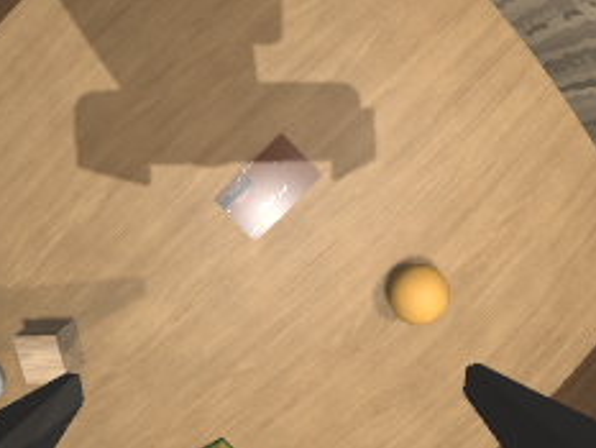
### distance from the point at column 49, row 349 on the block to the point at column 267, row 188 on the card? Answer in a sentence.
A straight line from the point at column 49, row 349 on the block to the point at column 267, row 188 on the card would be 25.2 centimetres long.

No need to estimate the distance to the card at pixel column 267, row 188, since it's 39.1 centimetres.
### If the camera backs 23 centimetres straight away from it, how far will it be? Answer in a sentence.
It works out to 62.1 centimetres.

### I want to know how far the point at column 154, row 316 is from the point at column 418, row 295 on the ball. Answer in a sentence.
The distance from the point at column 418, row 295 on the ball to the point at column 154, row 316 is 24.1 centimetres.

